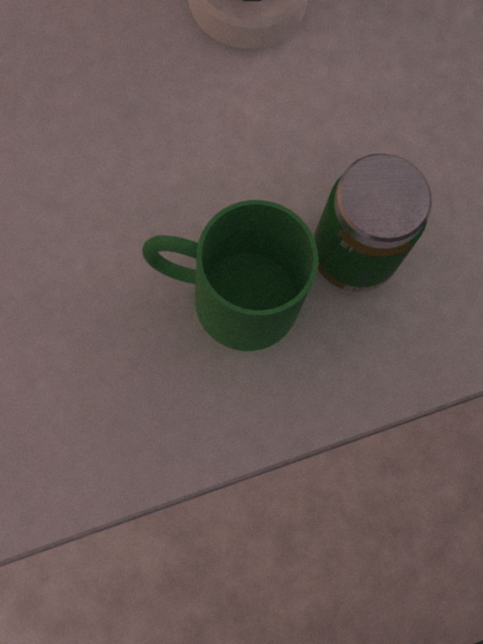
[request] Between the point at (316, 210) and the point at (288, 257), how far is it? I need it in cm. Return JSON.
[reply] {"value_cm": 6.3}
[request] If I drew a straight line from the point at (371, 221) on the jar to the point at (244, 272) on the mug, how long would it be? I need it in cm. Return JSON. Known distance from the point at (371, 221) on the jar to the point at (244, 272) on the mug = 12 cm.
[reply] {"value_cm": 12}
